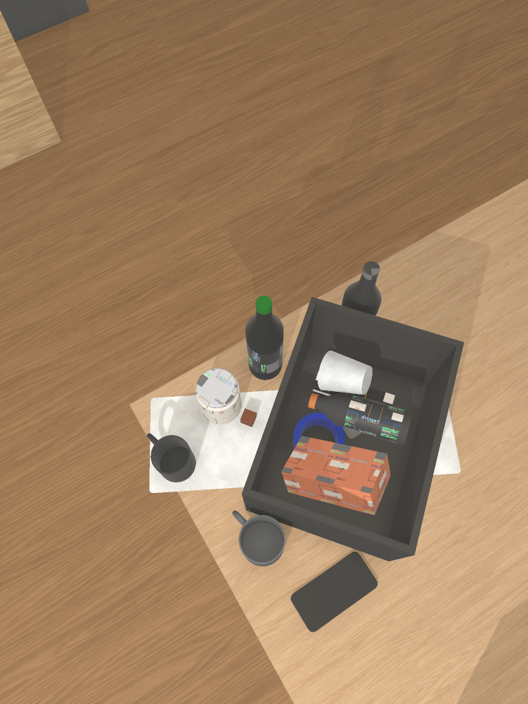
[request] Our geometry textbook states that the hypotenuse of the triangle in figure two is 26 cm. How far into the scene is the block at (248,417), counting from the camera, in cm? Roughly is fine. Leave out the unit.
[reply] 122
